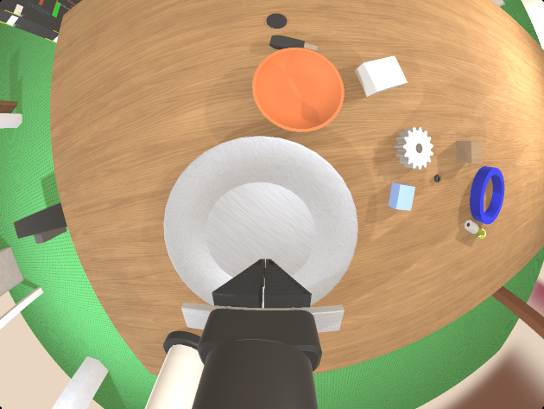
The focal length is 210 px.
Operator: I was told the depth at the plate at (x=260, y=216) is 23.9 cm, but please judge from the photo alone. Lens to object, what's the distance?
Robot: Approximately 23.1 cm
